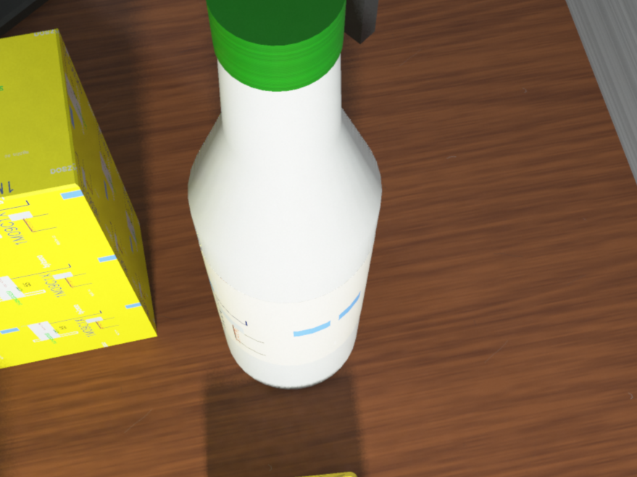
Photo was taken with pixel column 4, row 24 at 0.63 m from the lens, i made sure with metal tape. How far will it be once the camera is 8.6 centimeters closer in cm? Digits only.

54.4

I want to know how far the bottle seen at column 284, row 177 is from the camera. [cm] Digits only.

31.9

